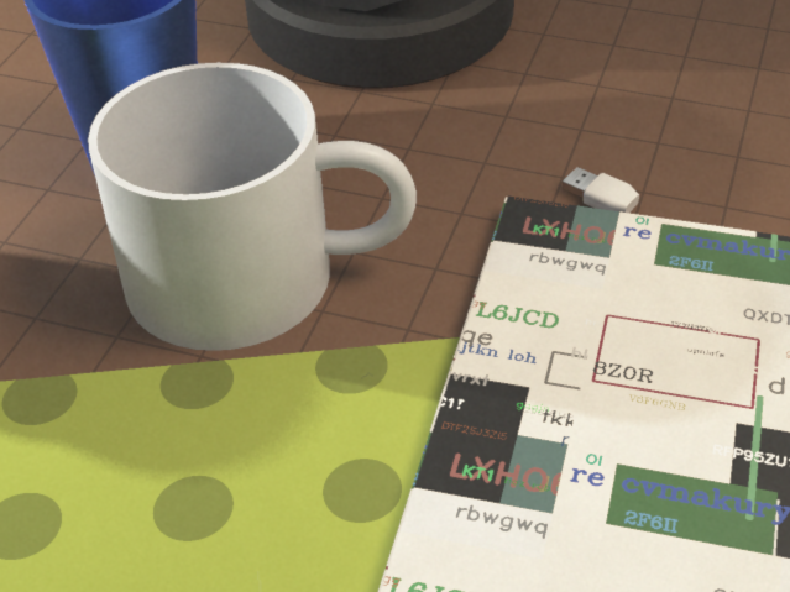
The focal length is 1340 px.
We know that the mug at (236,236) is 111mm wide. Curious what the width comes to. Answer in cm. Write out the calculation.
Actual size = 11.1 cm (from the question)
So the width is 11.1 cm.
